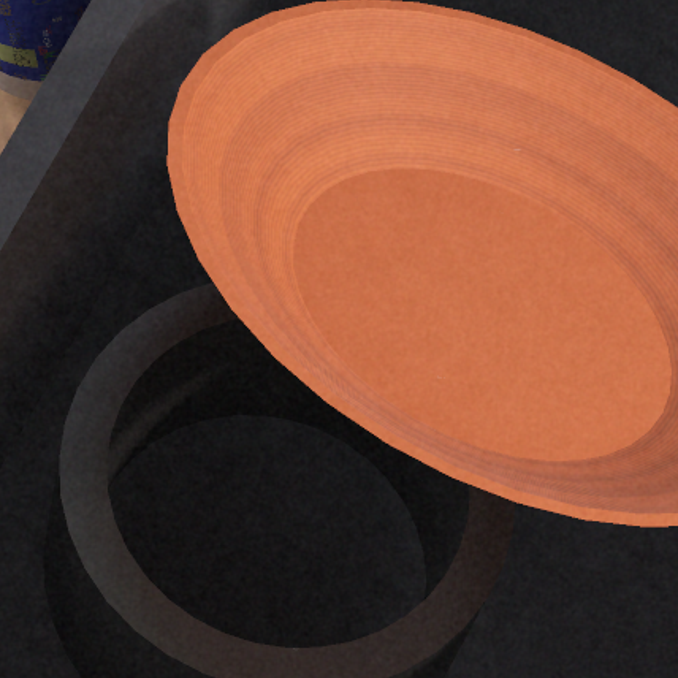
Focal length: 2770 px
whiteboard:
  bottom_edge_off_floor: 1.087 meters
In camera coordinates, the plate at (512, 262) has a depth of 0.566 meters.
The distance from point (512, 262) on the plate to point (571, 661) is 0.122 meters.
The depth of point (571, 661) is 0.646 meters.
